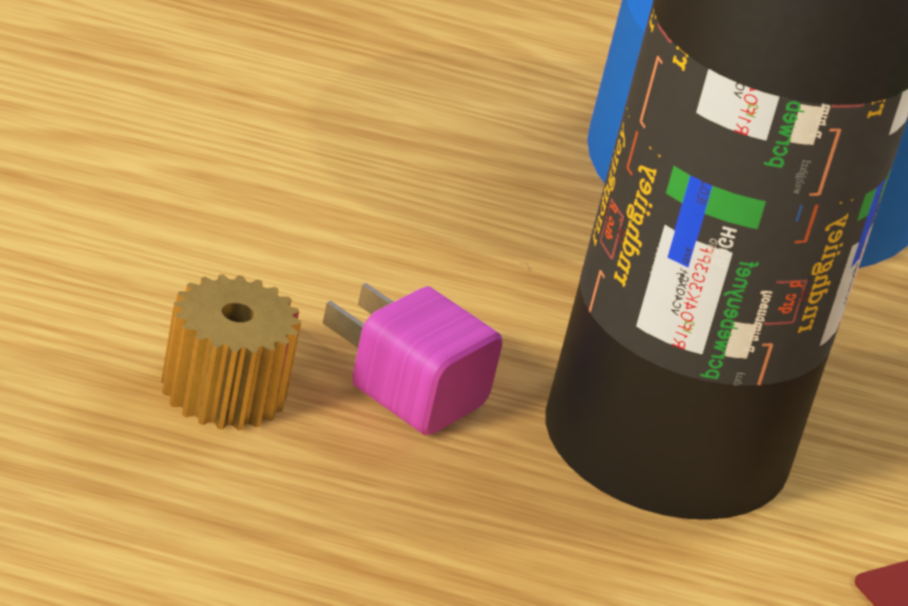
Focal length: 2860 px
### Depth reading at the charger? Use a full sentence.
The range from the camera to the charger is 0.66 metres.

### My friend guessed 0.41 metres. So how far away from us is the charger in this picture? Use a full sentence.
The camera is separated from the charger by 0.66 metres.

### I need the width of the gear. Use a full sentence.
The gear measures 0.03 metres across.

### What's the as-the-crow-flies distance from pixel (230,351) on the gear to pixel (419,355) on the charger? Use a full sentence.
As the crow flies, pixel (230,351) on the gear to pixel (419,355) on the charger is 0.05 metres.

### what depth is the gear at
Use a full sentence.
Measured from the camera, the gear is 0.65 metres away.

